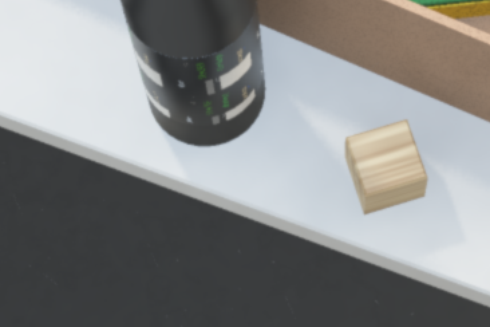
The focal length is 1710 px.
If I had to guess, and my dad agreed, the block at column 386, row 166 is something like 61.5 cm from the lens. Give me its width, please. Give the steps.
Depth ≈ 104.6 cm
Opposite edges: (352, 177), (420, 156)
Size in pixels = √((420 − 352)² + (177 − 156)²) = 71 px
Real size = depth × size in pixels ÷ focal length = 104.6 × 71 ÷ 1710 = 4.3 cm
